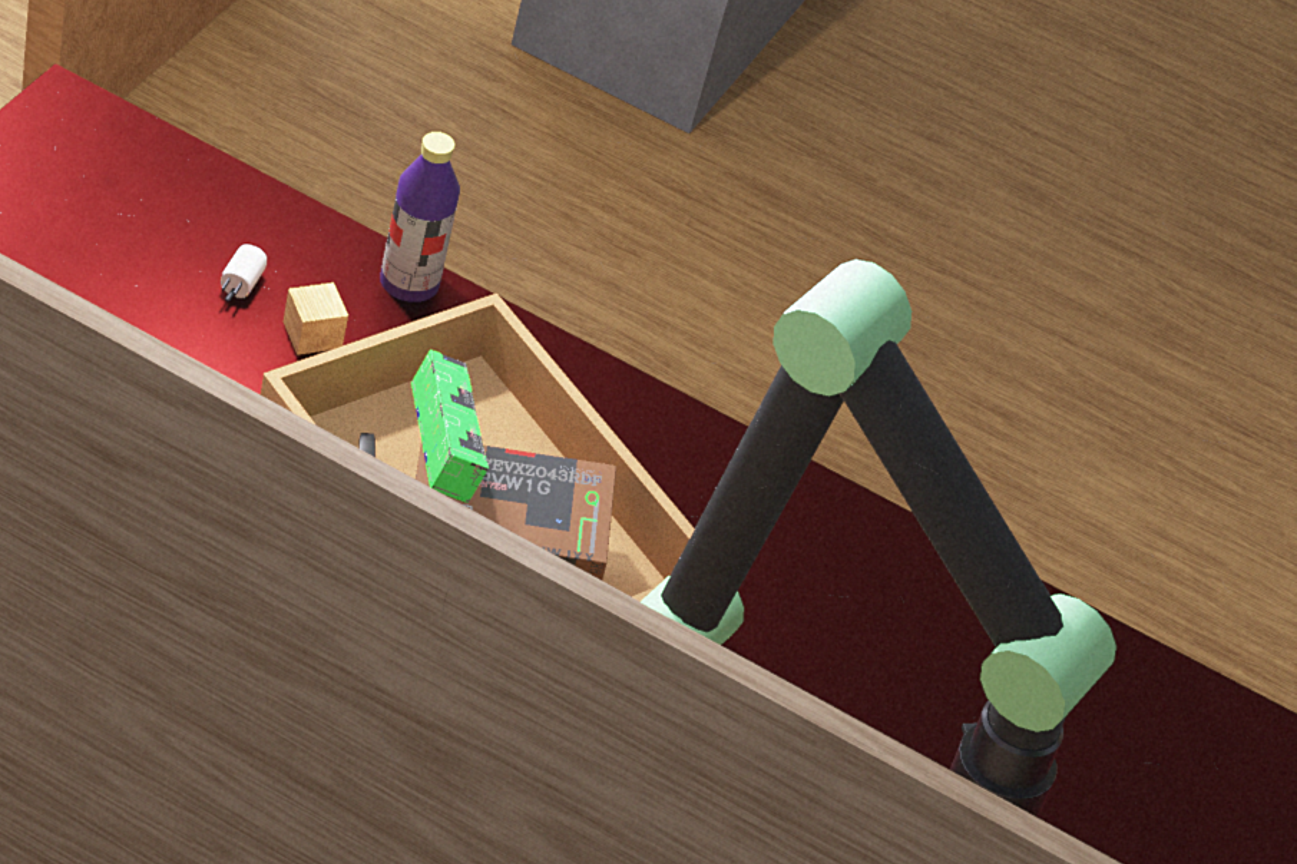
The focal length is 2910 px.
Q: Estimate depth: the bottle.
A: Roughly 2.81 meters.
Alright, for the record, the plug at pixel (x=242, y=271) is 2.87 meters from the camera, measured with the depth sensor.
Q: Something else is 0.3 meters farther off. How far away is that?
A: 3.17 meters.
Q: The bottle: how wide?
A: Roughly 0.06 meters.
